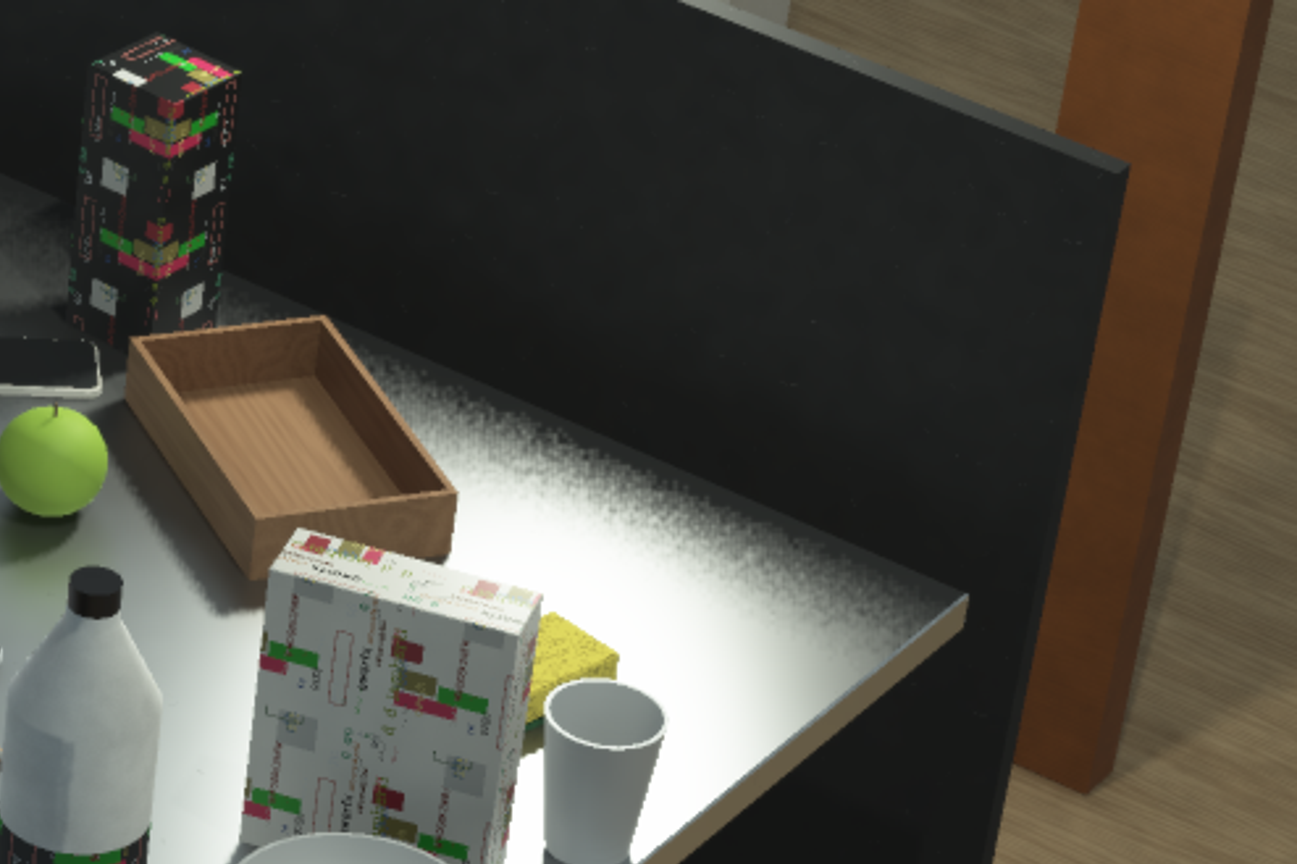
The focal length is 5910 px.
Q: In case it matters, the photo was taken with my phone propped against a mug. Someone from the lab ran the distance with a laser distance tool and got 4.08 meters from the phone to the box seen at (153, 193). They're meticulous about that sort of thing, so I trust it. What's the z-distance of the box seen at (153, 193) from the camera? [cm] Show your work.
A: Depth ≈ 408.0 cm (your figure)
There's nothing to calculate: the depth is 408.0 cm.
